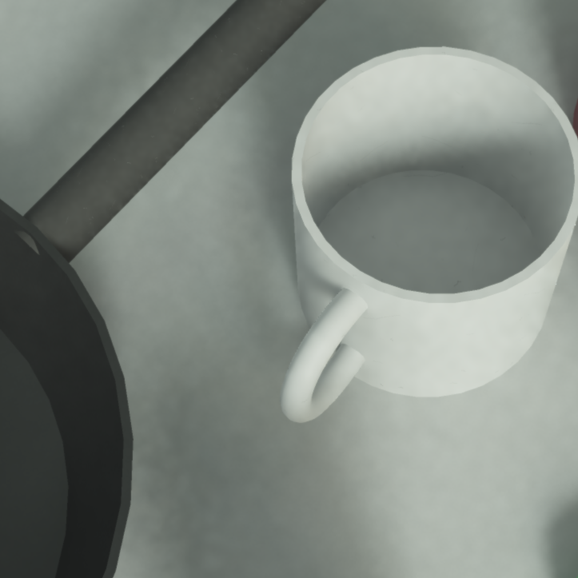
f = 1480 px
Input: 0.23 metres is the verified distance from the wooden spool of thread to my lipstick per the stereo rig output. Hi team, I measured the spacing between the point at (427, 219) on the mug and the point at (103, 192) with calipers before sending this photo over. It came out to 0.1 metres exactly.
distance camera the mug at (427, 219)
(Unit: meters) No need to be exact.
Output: The camera is 0.45 metres from the mug at (427, 219).
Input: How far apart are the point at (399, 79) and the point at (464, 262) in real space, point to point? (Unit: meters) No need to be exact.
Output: 0.06 metres
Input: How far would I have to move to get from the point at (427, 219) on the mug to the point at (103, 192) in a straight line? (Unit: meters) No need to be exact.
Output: Straight line: 0.1 metres.
